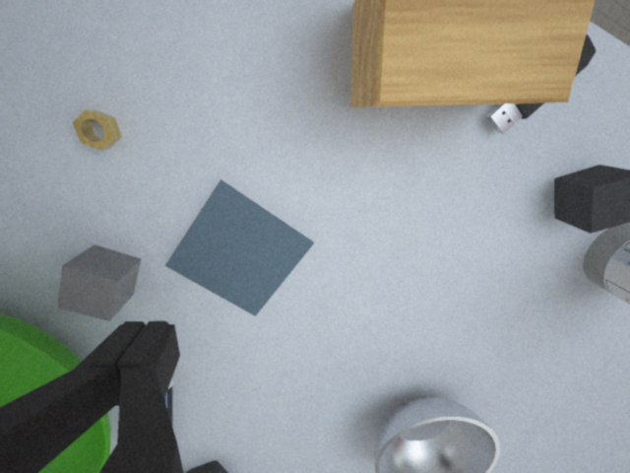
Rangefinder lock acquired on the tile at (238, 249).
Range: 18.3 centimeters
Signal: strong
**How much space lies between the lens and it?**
The depth is 18.3 centimeters.

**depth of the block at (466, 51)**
That's 10.2 centimeters.

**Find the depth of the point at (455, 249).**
19.3 centimeters from the camera.

